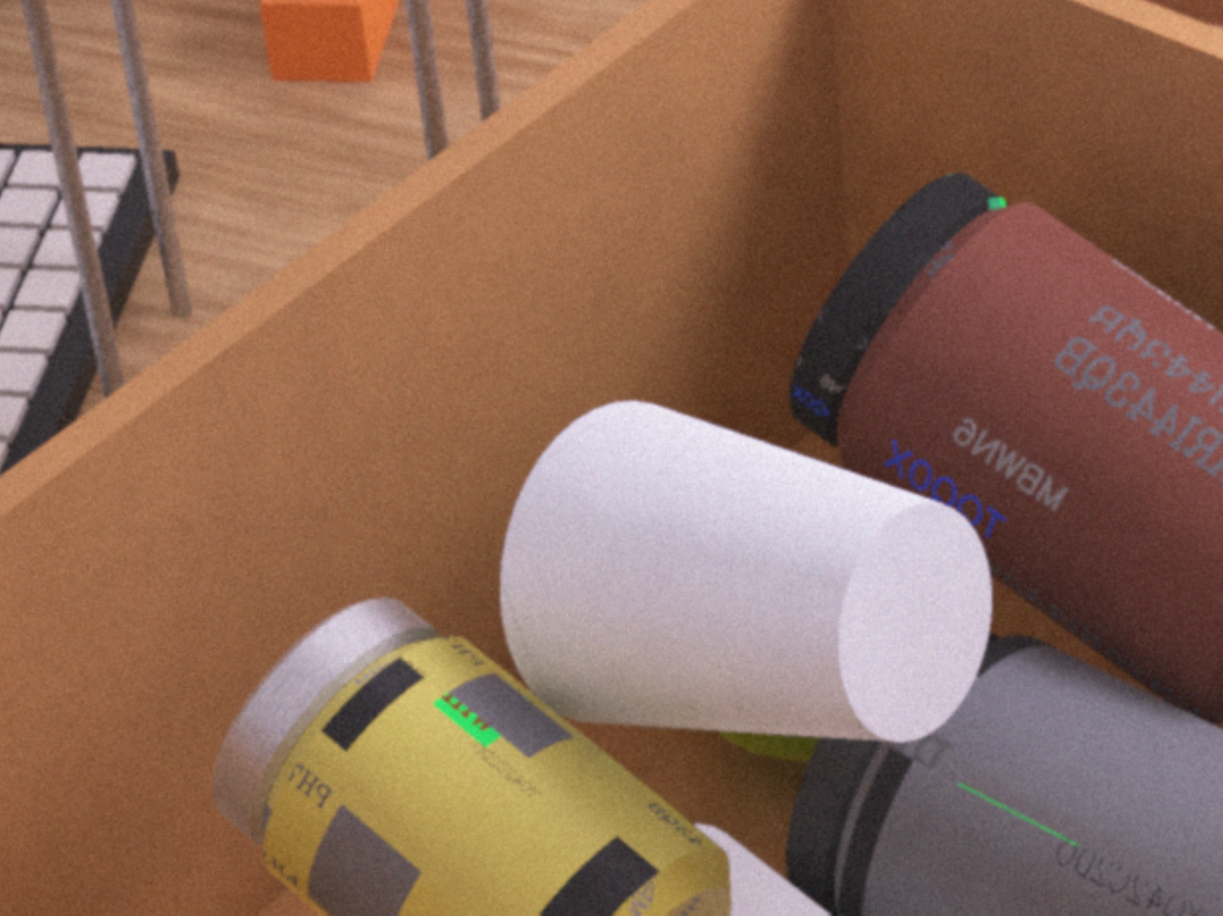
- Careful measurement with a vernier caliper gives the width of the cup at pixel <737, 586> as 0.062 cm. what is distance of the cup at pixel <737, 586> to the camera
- The cup at pixel <737, 586> sits about 0.831m away.
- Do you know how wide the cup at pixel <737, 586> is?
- That 0.062 cm doesn't fit this picture. I'd estimate 0.062m.
